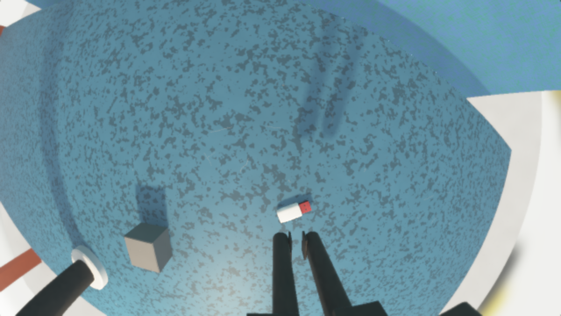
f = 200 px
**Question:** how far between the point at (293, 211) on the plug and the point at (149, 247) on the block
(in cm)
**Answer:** Approx. 17 cm.

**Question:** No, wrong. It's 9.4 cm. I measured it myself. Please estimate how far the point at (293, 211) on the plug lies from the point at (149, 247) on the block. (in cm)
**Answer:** 9.4 cm.

